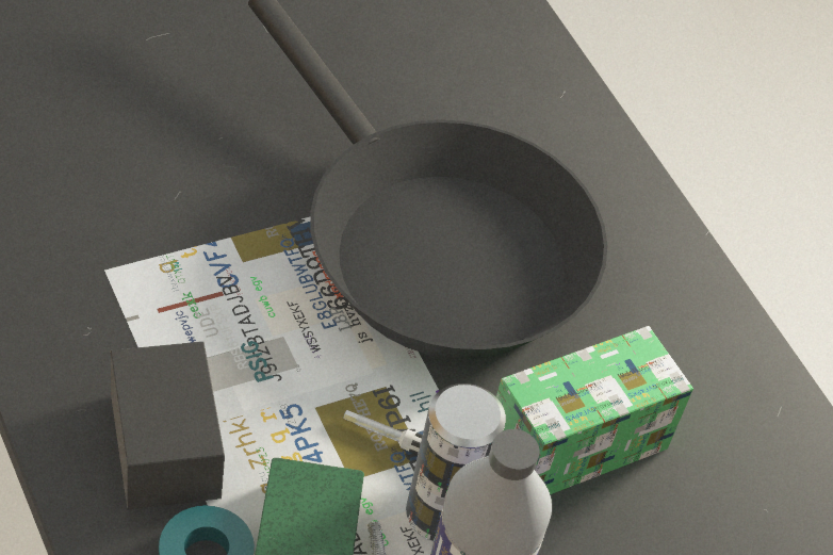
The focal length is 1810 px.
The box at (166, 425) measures 72 mm across.
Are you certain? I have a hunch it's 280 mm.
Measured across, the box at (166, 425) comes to 72 mm.
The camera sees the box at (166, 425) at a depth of 1287 mm.
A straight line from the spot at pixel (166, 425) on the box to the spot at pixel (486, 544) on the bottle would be 264 mm long.
